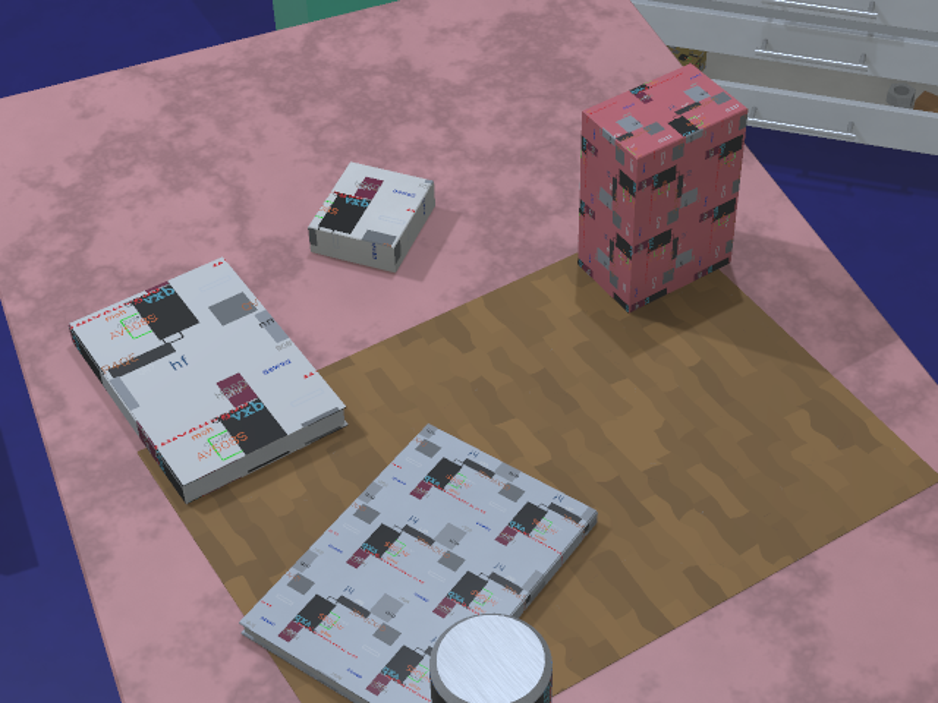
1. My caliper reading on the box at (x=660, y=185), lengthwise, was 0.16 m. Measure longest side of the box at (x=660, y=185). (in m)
0.16 m
